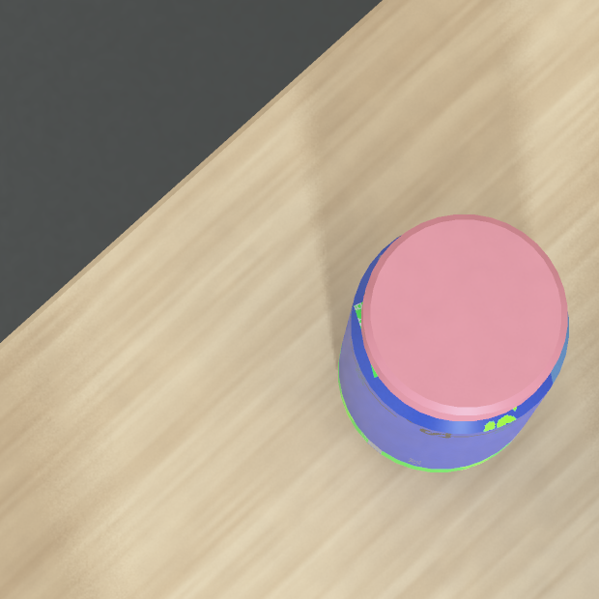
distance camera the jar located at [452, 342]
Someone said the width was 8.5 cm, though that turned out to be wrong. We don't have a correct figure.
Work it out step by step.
Actual span ≈ 6.3 cm
Opposite edges: (351, 309), (555, 378)
Span in pixels = √((555 - 351)² + (378 - 309)²) = 215 px
Focal length ≈ 3120 px
Depth = focal length × actual span / span in pixels = 3120 × 6.3 / 215 = 91.4 cm
